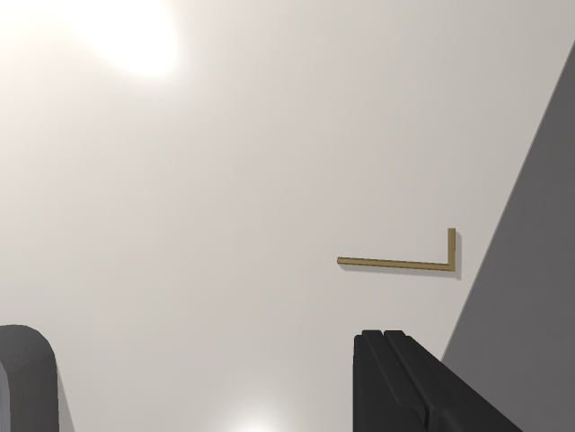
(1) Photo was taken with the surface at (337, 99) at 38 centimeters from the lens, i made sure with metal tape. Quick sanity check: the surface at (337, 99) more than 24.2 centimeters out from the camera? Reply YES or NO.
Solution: YES
